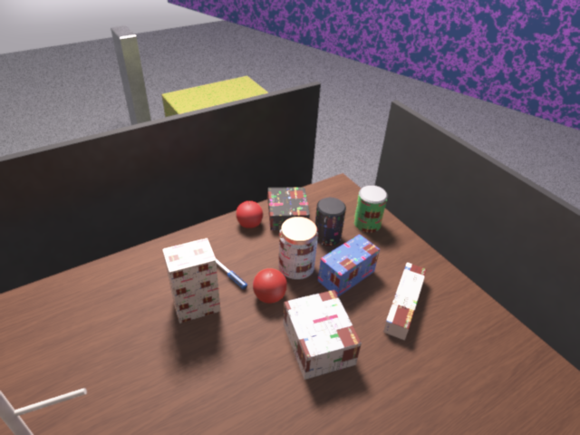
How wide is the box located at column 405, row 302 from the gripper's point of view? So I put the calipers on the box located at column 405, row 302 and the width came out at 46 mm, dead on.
From what you told me, 46 mm.

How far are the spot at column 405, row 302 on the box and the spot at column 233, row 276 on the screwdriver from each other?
Straight line: 394 mm.

